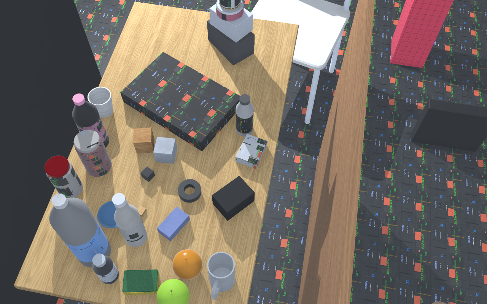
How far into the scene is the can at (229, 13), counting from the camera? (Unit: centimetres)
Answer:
~154 centimetres
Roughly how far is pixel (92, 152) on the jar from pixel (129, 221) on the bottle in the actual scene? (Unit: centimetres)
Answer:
~24 centimetres
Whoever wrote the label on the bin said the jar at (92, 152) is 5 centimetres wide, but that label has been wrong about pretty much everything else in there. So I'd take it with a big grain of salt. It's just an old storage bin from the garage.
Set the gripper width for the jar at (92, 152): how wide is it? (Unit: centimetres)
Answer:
~7 centimetres
